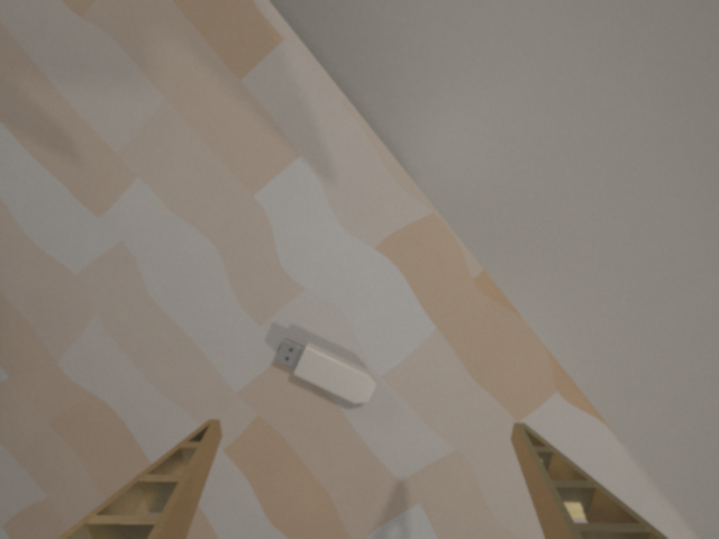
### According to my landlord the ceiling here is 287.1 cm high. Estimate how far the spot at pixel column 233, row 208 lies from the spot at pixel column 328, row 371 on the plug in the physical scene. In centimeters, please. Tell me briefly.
About 9.8 cm apart.

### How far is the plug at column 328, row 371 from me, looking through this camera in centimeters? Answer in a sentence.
The plug at column 328, row 371 sits about 21 cm away.

